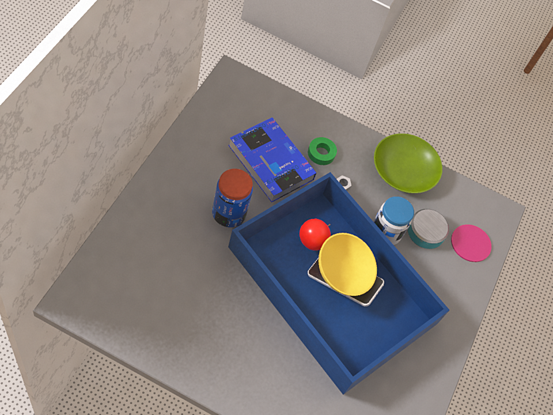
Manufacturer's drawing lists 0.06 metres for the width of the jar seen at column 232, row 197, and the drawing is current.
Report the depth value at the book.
~1.48 metres
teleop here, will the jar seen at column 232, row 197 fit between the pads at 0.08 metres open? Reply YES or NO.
YES
